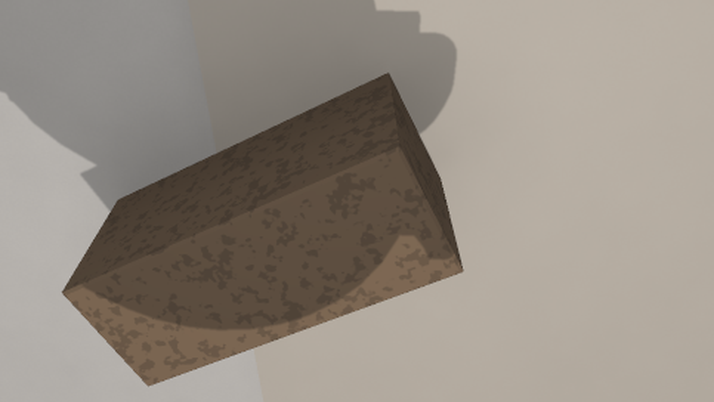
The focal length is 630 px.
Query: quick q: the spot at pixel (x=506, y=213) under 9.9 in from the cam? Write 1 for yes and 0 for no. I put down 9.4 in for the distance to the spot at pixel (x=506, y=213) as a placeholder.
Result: 1
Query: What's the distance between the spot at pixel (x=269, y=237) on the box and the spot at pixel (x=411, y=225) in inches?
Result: 1.3
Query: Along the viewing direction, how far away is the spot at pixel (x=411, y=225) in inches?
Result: 5.8
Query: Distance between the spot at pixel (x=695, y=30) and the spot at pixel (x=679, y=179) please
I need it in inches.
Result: 1.8
